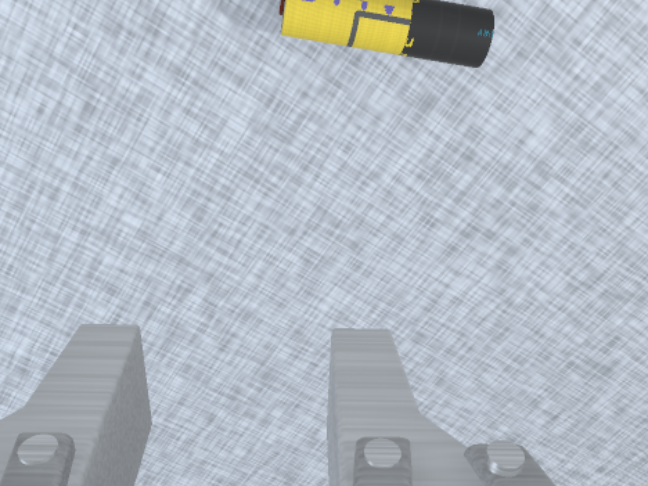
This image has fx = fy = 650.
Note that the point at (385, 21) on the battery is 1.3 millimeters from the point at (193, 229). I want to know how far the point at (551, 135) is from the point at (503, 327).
Roughly 85 millimeters.
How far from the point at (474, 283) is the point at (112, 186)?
Roughly 147 millimeters.
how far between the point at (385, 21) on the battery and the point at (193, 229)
That 1.3 millimeters doesn't fit this picture. I'd estimate 105 millimeters.
